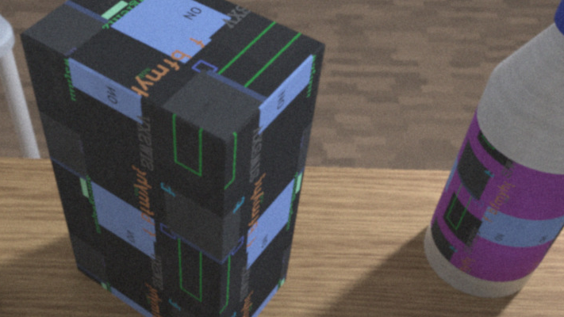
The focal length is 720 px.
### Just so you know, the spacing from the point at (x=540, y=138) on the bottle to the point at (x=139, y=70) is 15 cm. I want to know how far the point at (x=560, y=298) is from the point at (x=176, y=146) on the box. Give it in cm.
22.5 cm.

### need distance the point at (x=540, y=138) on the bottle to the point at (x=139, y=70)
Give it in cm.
15 cm.

